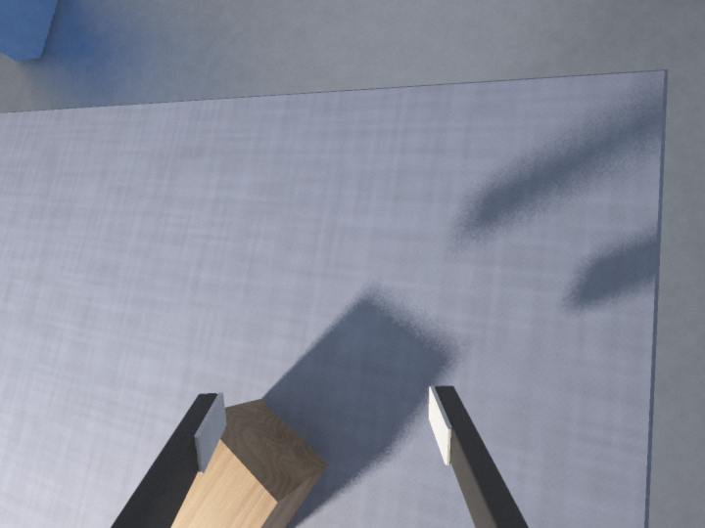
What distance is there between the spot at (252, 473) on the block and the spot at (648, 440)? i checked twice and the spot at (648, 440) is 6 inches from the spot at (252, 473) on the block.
6 inches
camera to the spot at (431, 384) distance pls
Depth: 7 inches.
